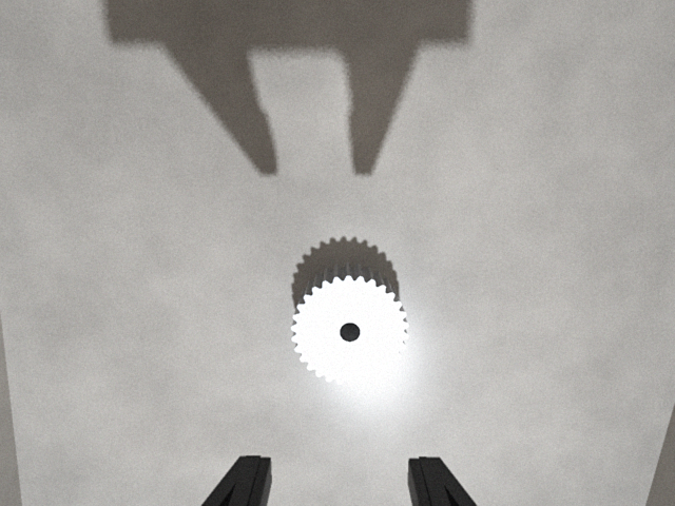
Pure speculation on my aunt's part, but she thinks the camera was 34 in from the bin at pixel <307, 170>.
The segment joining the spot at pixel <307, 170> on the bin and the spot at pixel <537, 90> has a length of 3.7 in.
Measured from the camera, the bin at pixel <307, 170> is 6.6 in away.
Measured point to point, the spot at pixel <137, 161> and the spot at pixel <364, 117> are 3.6 in apart.
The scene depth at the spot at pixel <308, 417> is 7.6 in.
